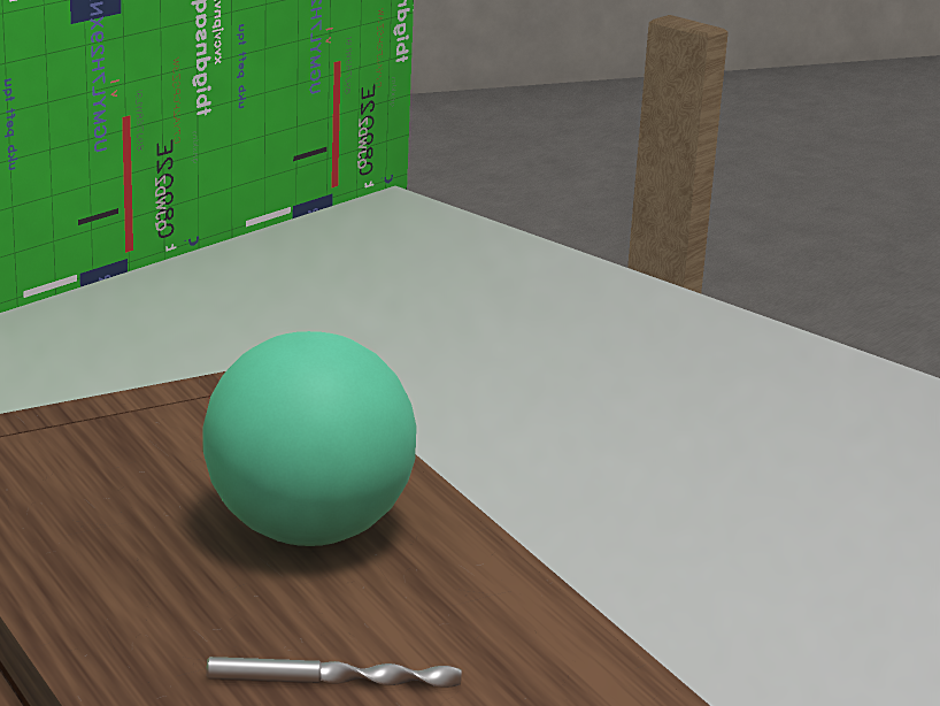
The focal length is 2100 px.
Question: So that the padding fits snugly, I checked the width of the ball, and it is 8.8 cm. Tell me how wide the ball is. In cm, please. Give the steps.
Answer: Actual span ≈ 8.8 cm (your figure)
No estimate is needed, so the answer is 8.8 cm.
